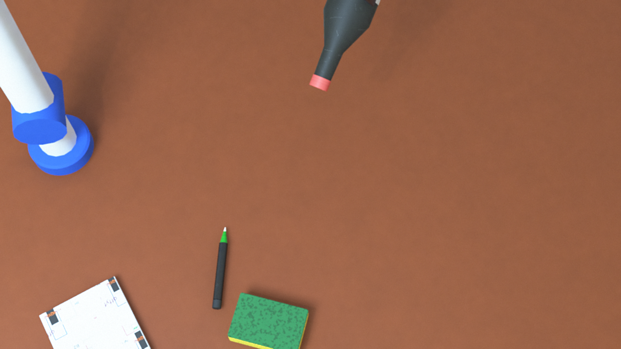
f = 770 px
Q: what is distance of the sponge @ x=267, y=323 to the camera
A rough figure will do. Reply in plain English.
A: The camera is separated from the sponge @ x=267, y=323 by 1.2 m.
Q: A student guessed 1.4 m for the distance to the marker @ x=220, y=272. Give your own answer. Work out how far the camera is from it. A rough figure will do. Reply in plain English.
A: Seen from the camera, the marker @ x=220, y=272 lies at a depth of 1.3 m.
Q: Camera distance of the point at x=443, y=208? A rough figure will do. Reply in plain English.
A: Along the camera's viewing axis, the point at x=443, y=208 is 1.4 m out.
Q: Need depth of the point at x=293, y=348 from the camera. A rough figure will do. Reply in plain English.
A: Measured from the camera, the point at x=293, y=348 is 1.2 m away.
